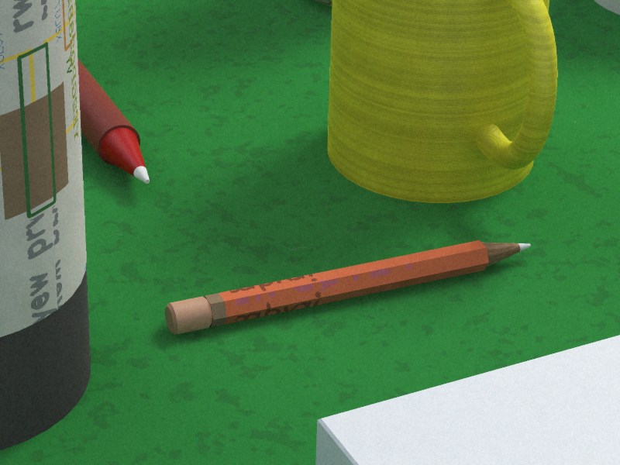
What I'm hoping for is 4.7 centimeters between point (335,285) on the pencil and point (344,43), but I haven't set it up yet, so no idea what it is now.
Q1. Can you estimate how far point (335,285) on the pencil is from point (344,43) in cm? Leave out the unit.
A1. 10.2

